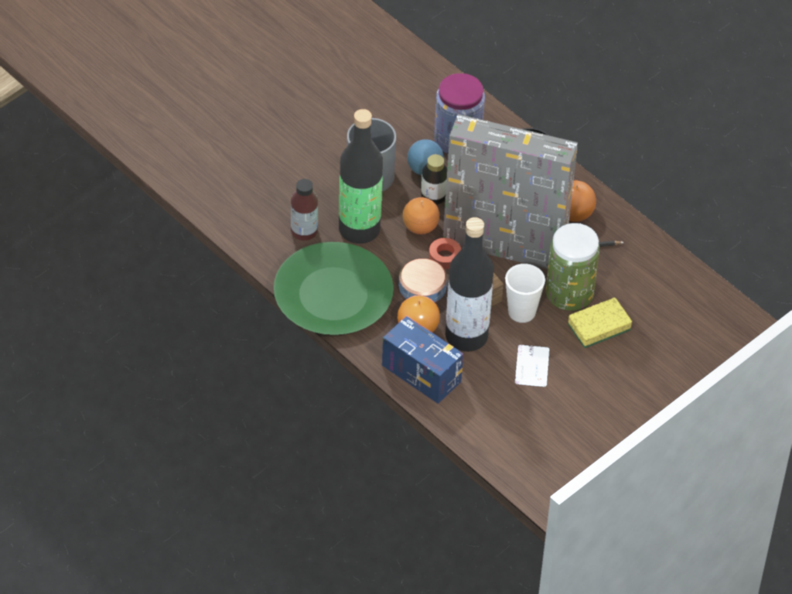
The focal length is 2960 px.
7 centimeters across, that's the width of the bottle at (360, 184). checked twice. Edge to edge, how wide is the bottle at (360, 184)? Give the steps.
Actual span ≈ 7.0 cm (given)
So the width is 7.0 cm.
